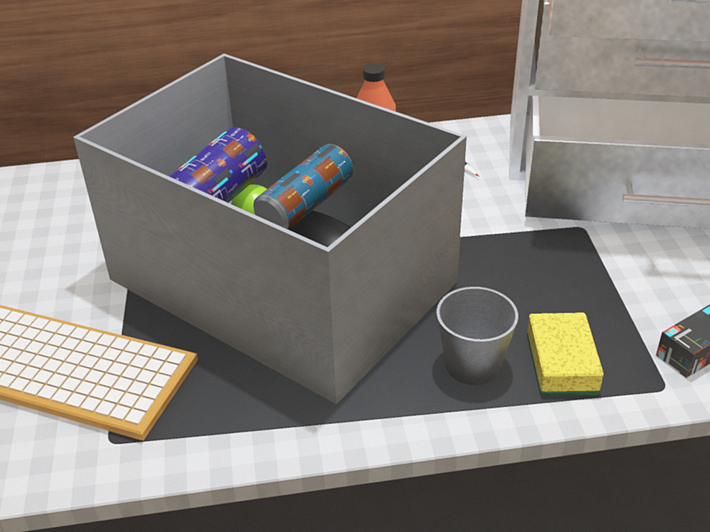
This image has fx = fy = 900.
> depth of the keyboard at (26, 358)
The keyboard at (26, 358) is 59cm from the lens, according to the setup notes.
59cm
